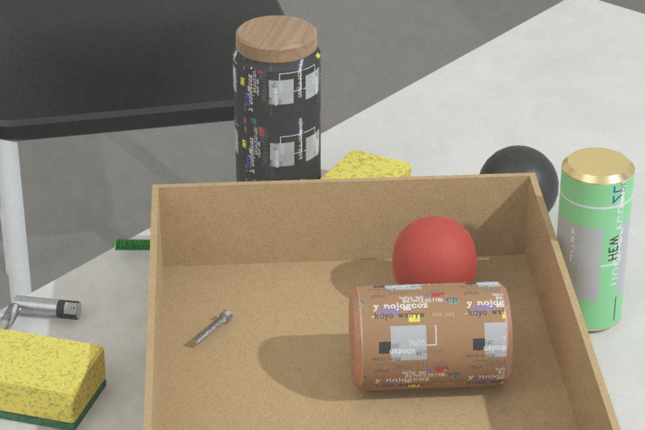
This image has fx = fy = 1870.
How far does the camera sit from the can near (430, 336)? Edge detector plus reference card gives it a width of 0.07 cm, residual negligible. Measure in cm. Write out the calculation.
0.07 cm can't be right, so I'll go by the picture.
Physical size: about 7.3 cm
Edges: (428, 284), (432, 387)
Apparent size = sqrt((432 - 428)^2 + (387 - 284)^2) = 103 px
Depth = focal length * physical size / apparent size = 1870 * 7.3 / 103 = 132.5 cm
